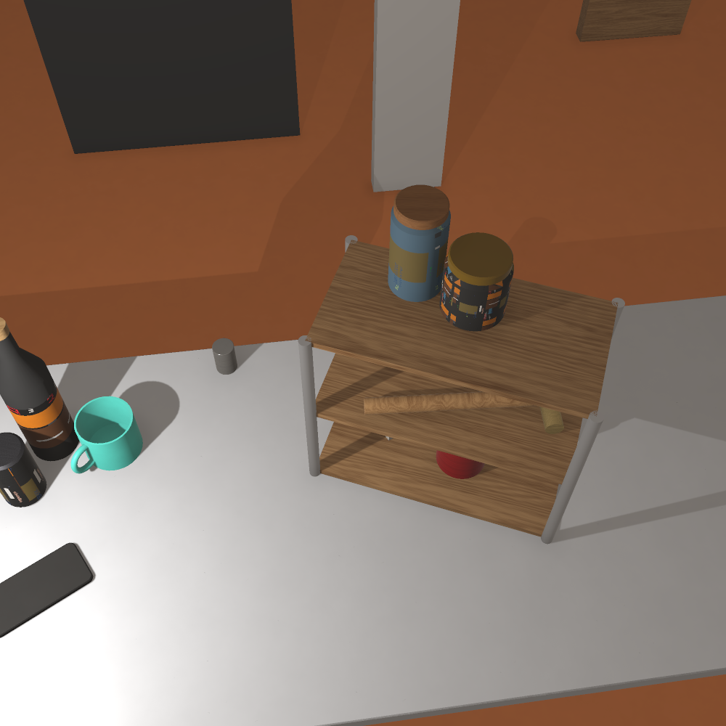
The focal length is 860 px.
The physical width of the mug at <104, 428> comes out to 0.102 m.
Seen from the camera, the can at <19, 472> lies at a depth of 1.276 m.
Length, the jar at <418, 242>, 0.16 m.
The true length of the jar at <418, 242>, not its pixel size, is 0.16 m.
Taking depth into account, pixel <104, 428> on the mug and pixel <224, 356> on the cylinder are 0.235 m apart.
